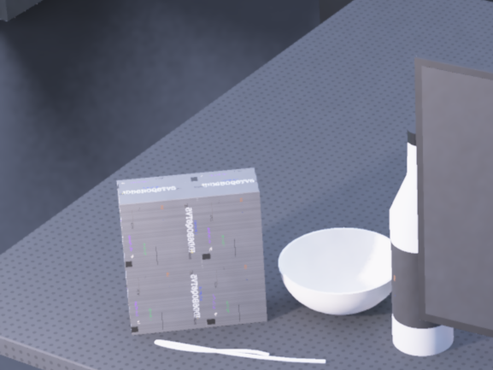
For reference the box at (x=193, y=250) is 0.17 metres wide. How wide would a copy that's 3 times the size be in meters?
0.51 metres.
